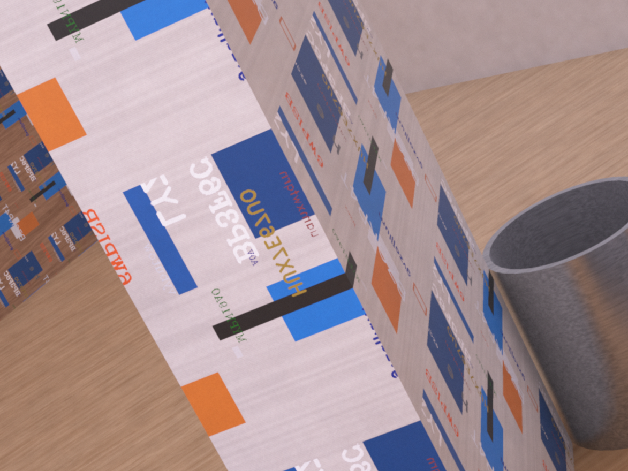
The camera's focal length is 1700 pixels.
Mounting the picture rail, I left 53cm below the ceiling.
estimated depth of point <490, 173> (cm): 350.8
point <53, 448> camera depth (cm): 325.8
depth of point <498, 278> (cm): 64.4
